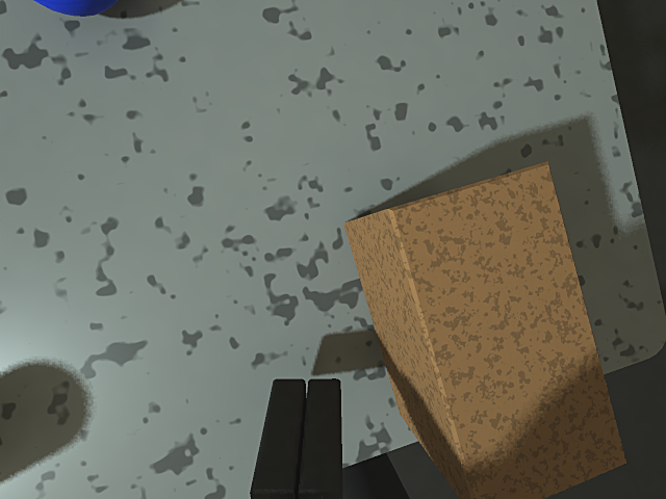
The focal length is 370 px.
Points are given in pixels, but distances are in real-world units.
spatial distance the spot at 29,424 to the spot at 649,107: 120.3 cm
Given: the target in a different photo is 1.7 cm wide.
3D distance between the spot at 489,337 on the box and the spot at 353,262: 6.5 cm
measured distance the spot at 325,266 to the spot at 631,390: 107.6 cm
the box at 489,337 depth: 8.6 cm
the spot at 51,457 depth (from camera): 12.7 cm
